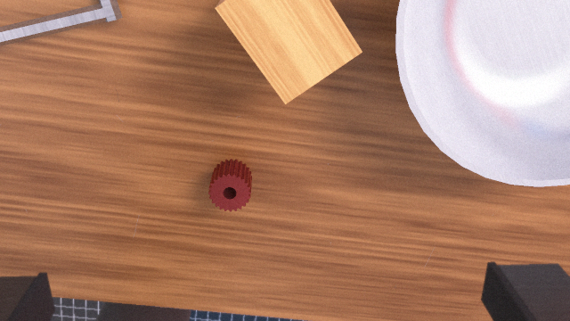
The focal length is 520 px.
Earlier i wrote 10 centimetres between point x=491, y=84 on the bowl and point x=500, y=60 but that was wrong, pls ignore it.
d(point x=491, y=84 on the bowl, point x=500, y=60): 1.1 centimetres.
